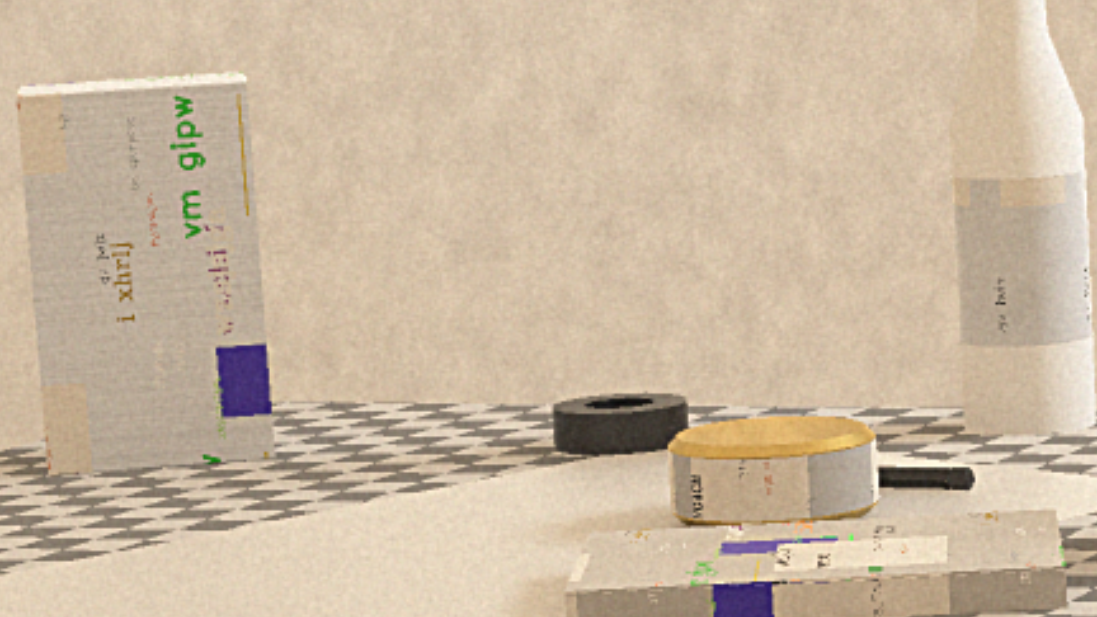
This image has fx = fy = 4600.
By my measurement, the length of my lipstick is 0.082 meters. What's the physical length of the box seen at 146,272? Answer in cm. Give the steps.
Depth ≈ 208.7 cm
Edge pixels: (130, 80), (160, 465)
Apparent size = √((160 − 130)² + (465 − 80)²) = 386 px
True size = depth × apparent size / focal length = 208.7 × 386 / 4600 = 17.5 cm
